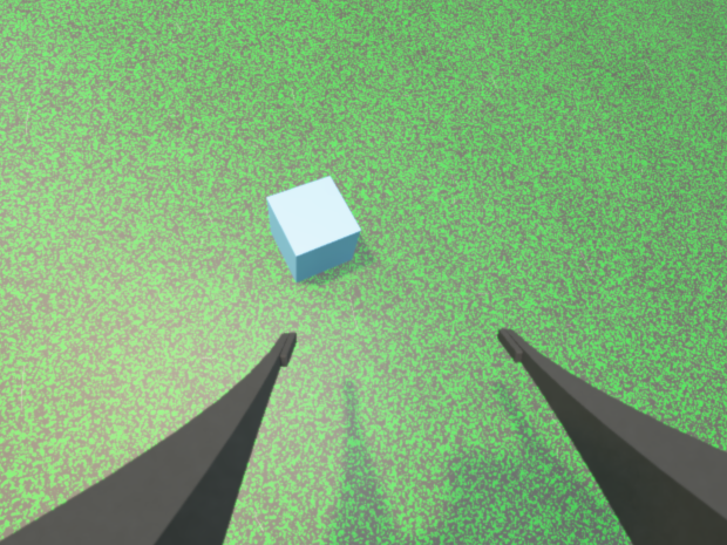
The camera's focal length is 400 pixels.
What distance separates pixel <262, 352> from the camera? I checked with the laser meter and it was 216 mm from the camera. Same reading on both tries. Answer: 216 mm
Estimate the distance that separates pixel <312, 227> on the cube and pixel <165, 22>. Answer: ~221 mm
